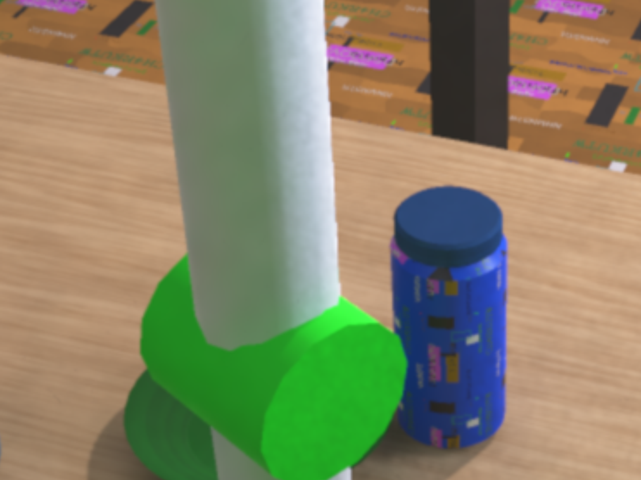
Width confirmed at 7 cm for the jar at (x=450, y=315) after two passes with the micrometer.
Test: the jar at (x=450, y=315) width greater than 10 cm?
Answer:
no
